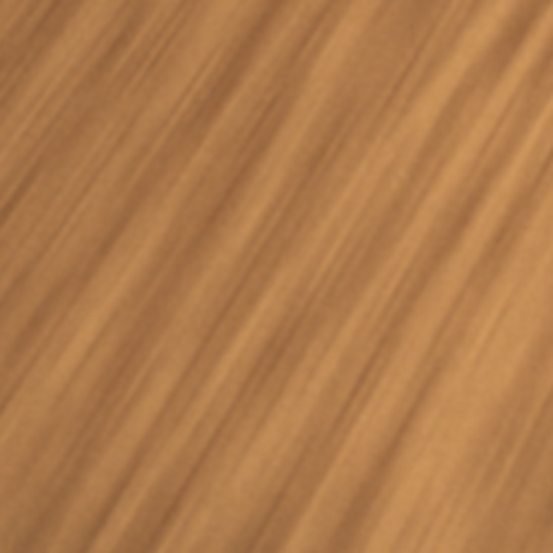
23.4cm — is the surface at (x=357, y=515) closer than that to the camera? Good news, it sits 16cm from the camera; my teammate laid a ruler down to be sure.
yes
